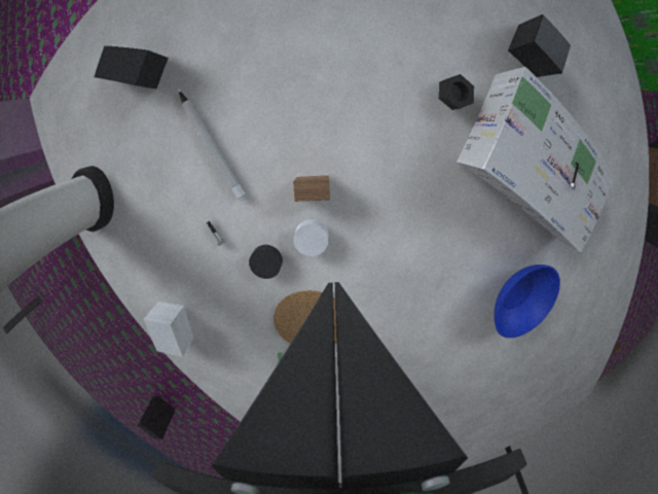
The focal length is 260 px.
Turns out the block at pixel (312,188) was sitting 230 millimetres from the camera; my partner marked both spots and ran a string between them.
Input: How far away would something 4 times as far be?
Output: 920 millimetres
